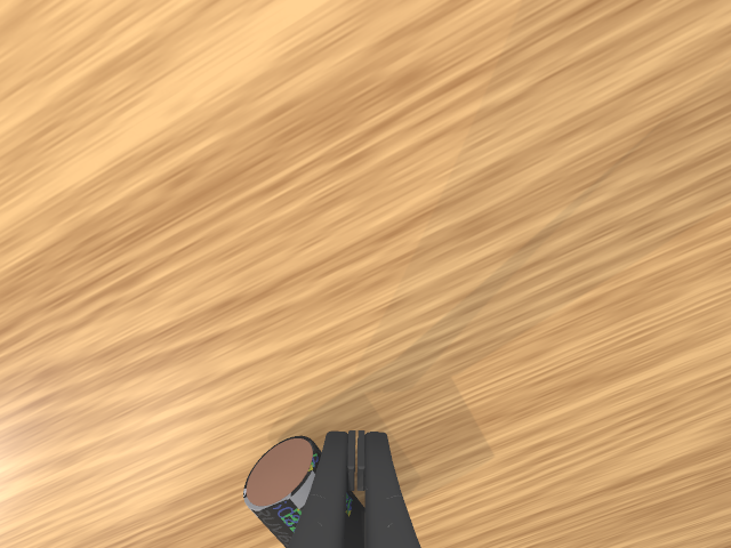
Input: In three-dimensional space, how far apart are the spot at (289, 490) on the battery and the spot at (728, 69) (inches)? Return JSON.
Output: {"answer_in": 6.1}
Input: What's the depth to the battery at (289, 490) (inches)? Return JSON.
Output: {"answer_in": 5.1}
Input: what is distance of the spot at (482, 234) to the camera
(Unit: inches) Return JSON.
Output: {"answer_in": 4.9}
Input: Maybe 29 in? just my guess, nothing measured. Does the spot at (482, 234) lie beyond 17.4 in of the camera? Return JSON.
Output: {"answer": false}
